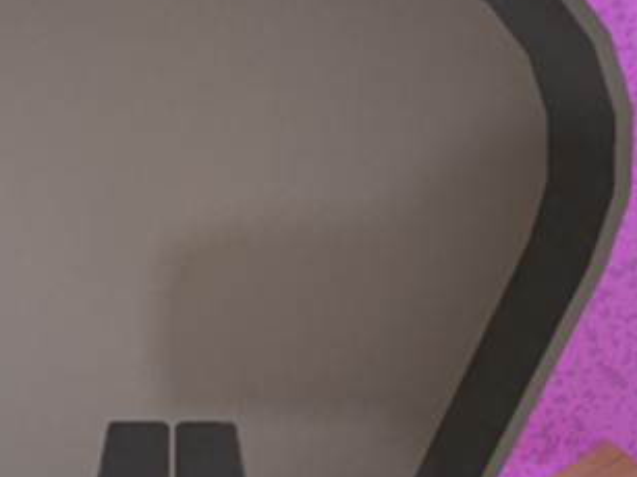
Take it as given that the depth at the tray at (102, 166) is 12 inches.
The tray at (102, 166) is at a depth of 12 inches.
